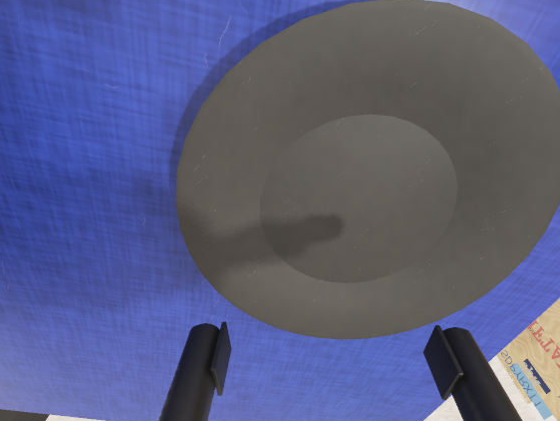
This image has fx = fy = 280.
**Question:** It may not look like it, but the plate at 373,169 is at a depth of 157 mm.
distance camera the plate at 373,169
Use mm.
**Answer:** It's 157 mm.

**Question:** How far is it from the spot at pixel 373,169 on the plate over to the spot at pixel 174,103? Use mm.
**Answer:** It comes to 112 mm.

